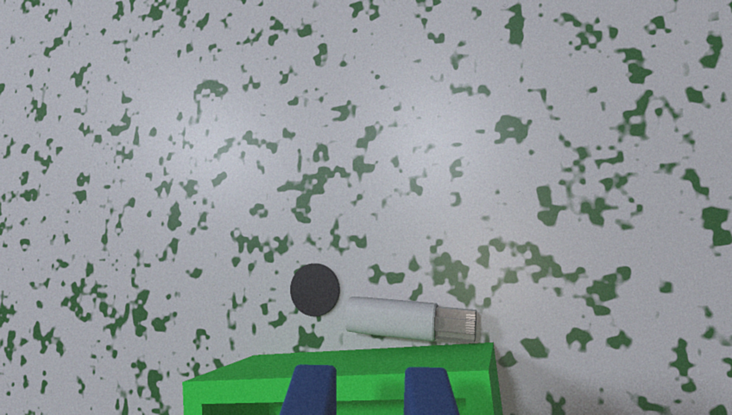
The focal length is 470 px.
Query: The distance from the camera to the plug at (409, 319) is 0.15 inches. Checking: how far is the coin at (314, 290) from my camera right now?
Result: 8.1 inches
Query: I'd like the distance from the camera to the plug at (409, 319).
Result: That 0.15 inches doesn't fit this picture. I'd estimate 7.1 inches.
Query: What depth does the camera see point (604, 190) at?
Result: 7 inches
